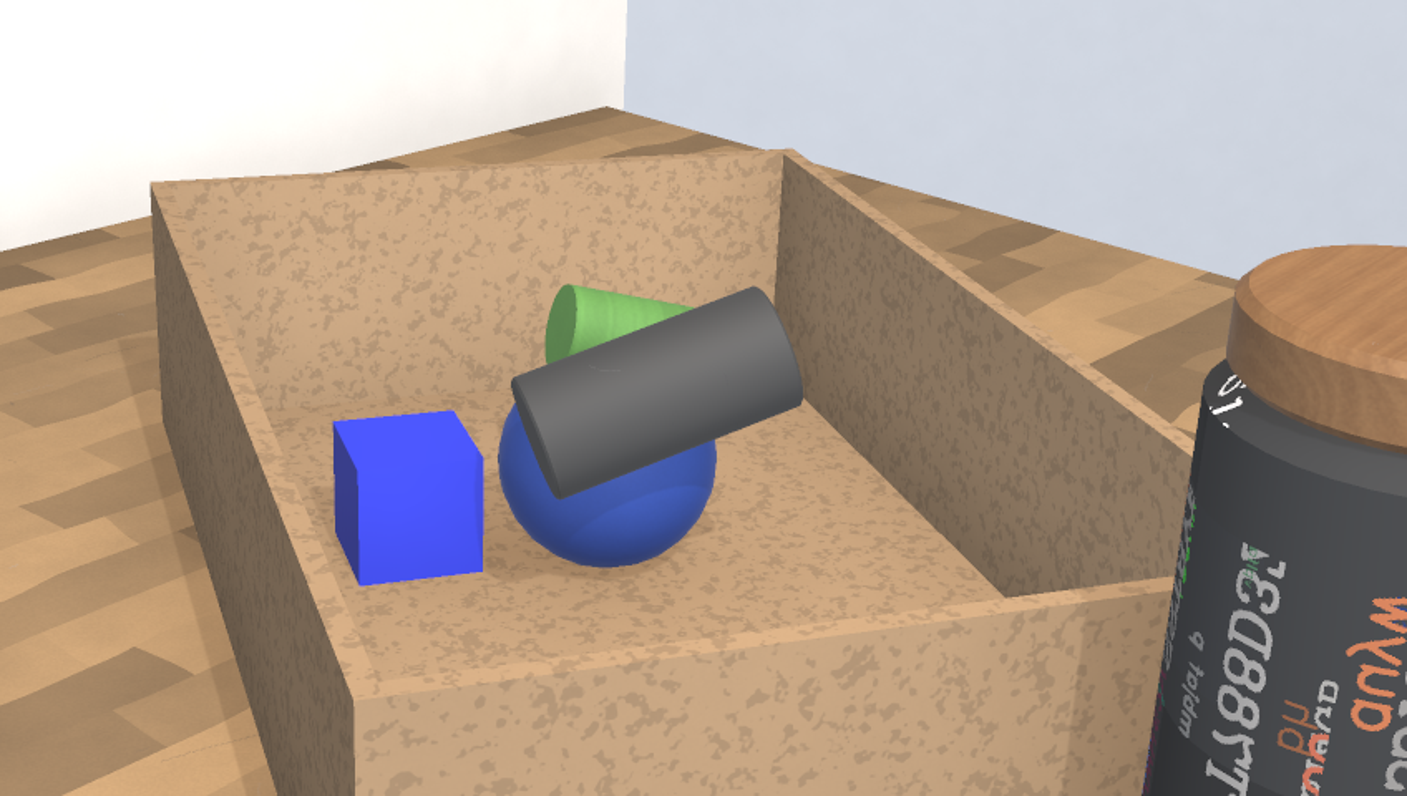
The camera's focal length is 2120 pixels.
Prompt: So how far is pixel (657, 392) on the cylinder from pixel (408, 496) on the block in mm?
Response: approximately 79mm

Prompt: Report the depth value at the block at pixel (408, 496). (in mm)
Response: approximately 536mm

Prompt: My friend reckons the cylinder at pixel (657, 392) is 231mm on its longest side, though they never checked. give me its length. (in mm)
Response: approximately 66mm

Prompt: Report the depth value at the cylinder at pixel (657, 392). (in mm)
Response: approximately 497mm

